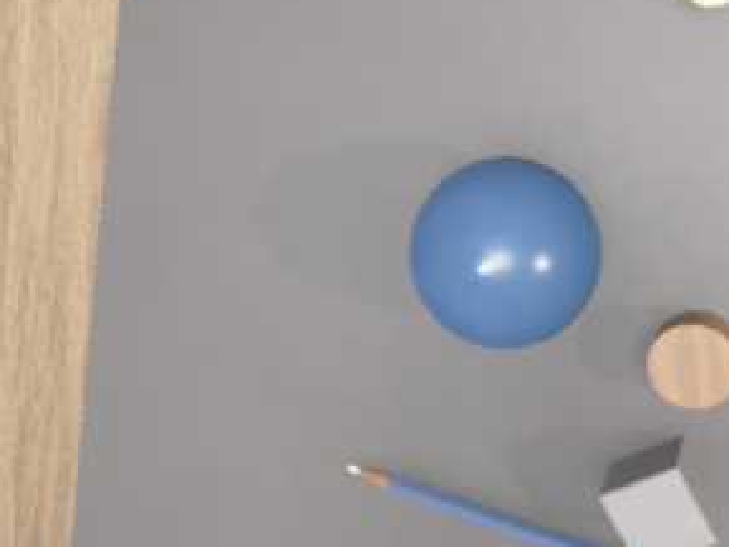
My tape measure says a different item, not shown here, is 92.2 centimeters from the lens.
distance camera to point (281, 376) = 38.4 centimeters
